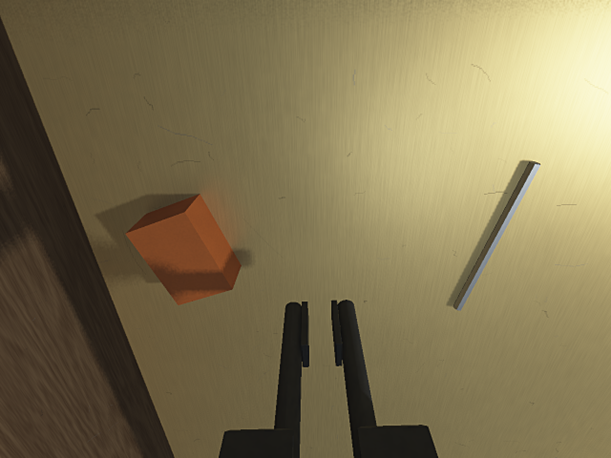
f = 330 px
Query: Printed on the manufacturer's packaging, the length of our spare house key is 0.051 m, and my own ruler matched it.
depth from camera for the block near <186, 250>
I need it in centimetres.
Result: ~13.9 cm
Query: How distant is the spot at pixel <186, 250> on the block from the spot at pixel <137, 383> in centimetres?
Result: ~35.5 cm
